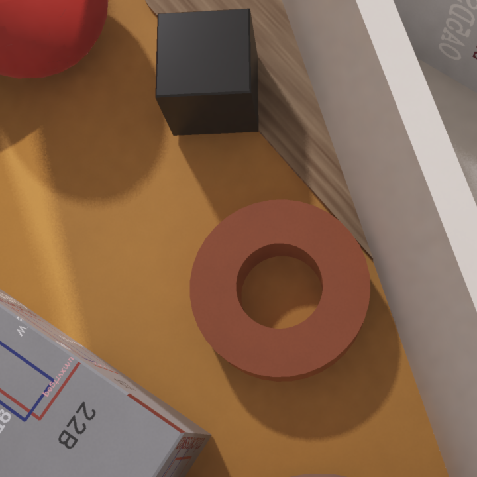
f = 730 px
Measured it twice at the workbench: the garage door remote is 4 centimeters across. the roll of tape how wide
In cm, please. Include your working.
Depth: about 26.6 cm
Endpoints: (217, 225), (345, 353)
Span in pixels = sqrt((345 - 217)^2 + (353 - 225)^2) = 181 px
Real span = depth * span in pixels / focal length = 26.6 * 181 / 730 = 6.6 cm
